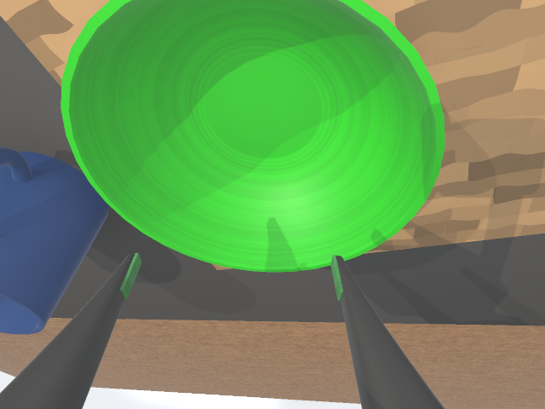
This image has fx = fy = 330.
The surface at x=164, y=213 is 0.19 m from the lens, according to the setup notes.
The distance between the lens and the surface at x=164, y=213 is 0.19 m.
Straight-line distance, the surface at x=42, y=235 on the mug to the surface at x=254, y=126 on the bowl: 0.15 m.
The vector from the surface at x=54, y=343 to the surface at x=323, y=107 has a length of 0.15 m.
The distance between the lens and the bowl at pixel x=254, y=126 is 0.19 m.
